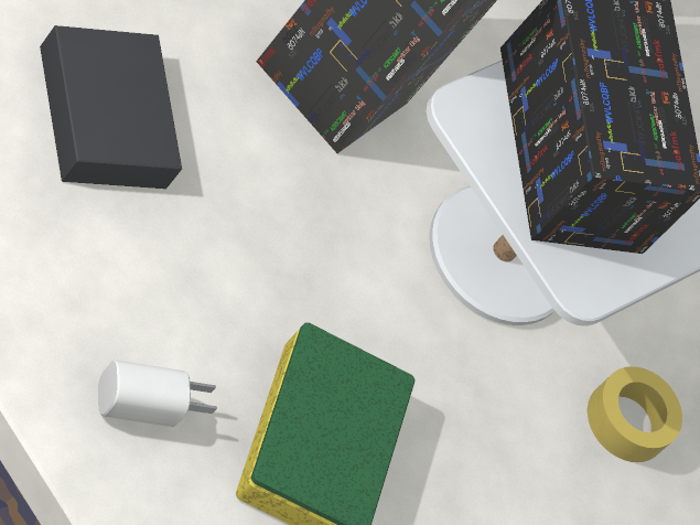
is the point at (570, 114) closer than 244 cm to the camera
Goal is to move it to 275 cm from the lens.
yep

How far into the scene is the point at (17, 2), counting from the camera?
217 cm

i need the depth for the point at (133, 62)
215 cm

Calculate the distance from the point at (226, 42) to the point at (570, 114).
23 cm

